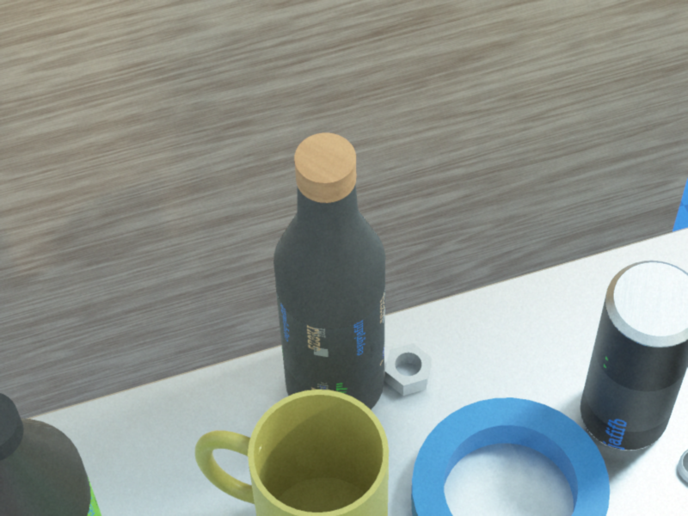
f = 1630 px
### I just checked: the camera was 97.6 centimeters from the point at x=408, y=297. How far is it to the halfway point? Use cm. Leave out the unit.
48.8

